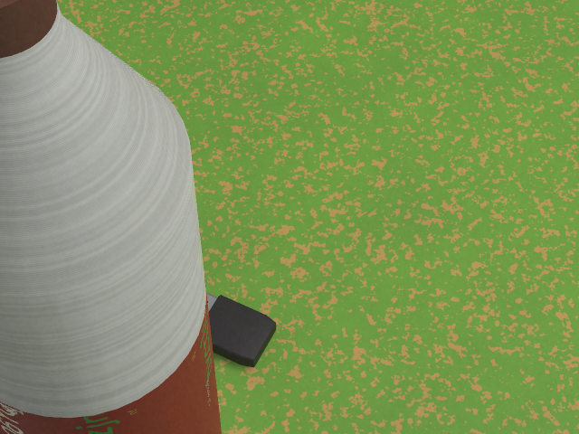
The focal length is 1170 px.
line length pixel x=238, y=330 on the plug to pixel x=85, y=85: 0.278 metres
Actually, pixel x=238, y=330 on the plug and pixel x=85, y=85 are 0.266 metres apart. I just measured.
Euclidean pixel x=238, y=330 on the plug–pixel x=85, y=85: 0.266 metres
